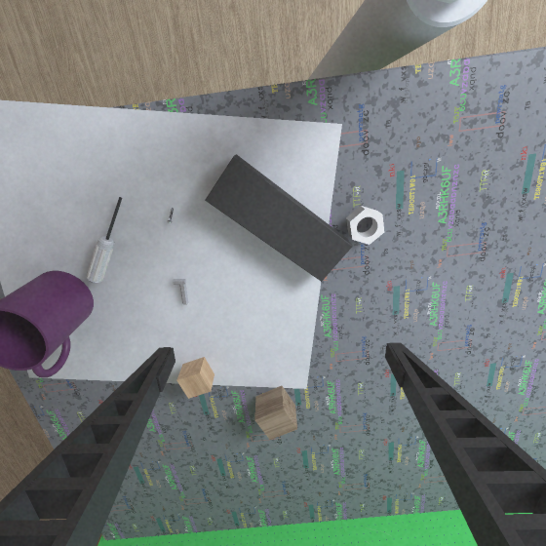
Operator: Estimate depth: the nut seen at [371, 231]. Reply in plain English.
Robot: Looks like 39 centimetres.
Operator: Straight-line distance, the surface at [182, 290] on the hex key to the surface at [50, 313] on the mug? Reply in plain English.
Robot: That's roughly 15 centimetres.
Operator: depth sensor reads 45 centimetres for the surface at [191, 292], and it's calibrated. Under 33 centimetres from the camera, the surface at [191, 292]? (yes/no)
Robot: no
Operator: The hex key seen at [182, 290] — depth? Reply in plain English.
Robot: 44 centimetres from the camera.
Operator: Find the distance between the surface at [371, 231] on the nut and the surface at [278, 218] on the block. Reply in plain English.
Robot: I get 12 centimetres.
